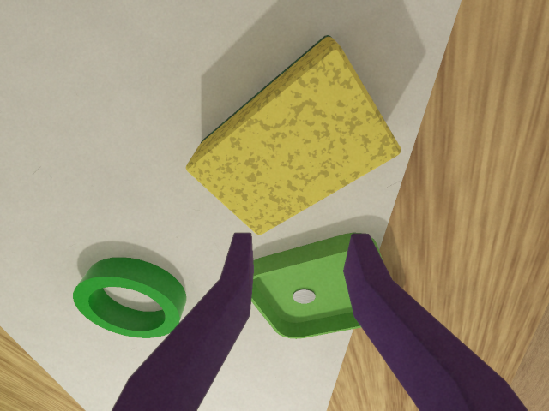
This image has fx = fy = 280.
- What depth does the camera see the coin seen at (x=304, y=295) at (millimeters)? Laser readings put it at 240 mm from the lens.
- 240 mm
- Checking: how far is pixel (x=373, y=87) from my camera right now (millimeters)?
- 144 mm
